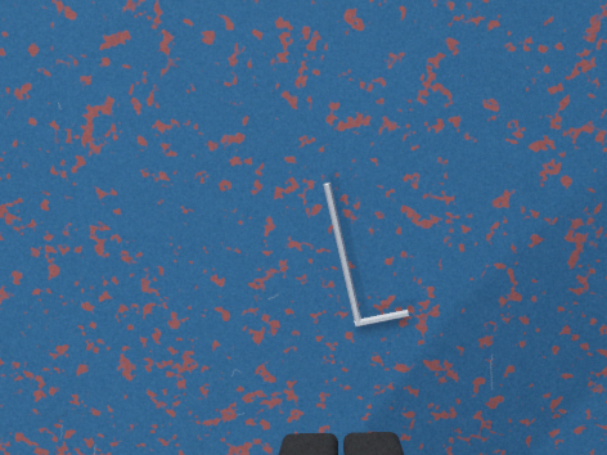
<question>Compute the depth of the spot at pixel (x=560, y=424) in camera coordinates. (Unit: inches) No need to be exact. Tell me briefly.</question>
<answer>The depth is 12 inches.</answer>
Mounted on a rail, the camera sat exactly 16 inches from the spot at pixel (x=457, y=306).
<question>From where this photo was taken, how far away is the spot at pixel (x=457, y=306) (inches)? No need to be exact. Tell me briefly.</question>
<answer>16 inches from the camera.</answer>
